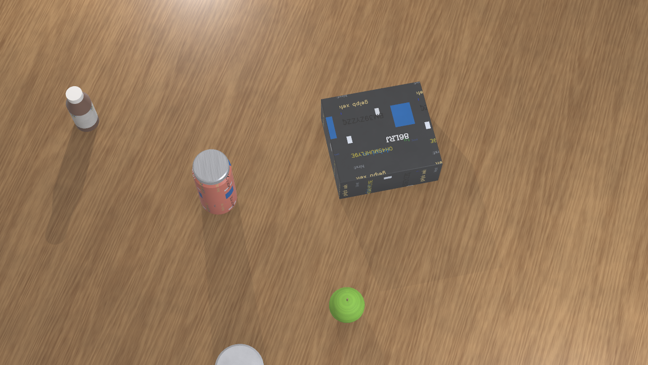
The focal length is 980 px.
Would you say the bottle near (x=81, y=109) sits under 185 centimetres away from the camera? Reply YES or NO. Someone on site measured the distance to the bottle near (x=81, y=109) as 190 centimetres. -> NO.
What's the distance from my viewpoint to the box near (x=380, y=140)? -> 188 centimetres.
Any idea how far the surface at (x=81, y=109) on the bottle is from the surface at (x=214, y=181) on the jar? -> 33 centimetres.
